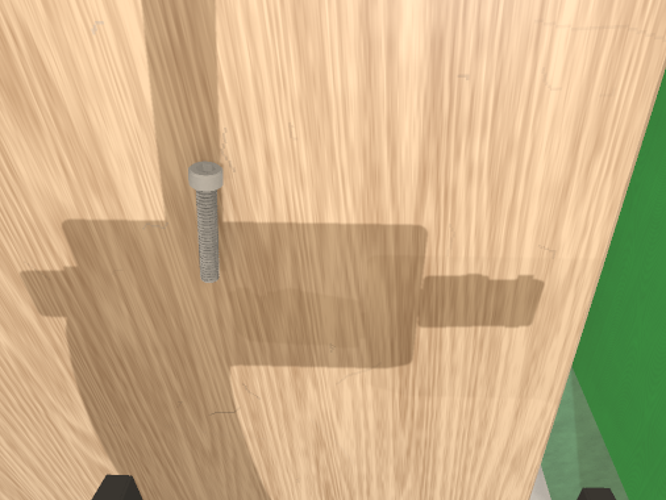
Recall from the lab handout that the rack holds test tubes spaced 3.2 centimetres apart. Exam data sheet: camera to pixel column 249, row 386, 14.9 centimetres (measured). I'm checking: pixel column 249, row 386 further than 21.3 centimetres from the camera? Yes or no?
No.
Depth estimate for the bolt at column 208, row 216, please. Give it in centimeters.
10.8 centimetres.
